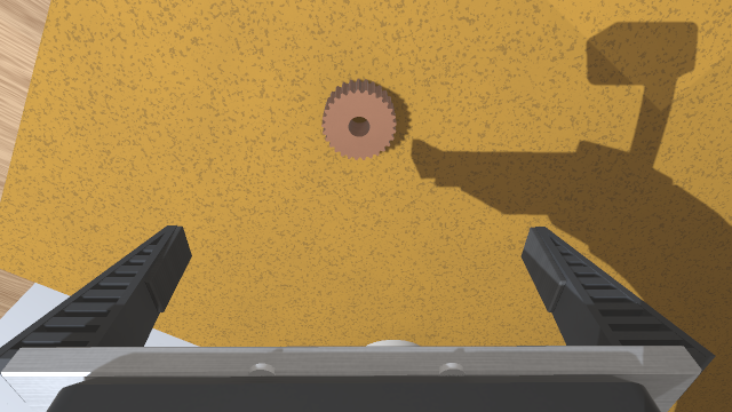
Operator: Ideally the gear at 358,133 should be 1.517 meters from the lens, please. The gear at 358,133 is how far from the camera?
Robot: Approximately 0.261 meters
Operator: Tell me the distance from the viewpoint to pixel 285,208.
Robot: Approximately 0.315 meters
